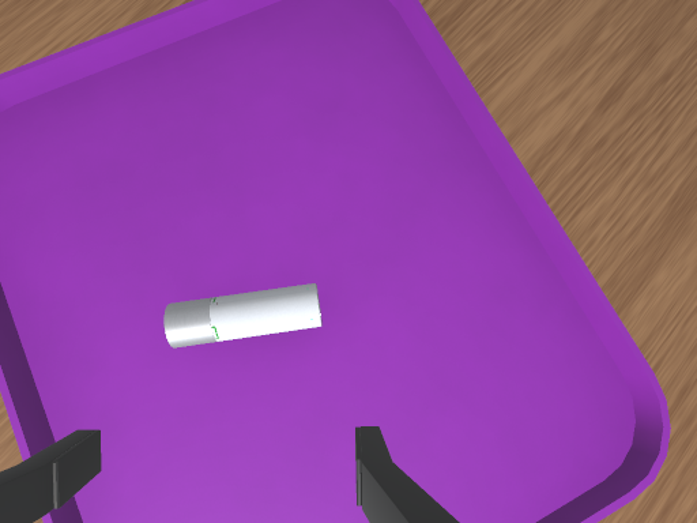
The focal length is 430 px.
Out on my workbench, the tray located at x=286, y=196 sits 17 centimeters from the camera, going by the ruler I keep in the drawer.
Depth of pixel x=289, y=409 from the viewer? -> around 15 centimeters
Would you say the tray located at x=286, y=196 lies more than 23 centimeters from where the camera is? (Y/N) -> N
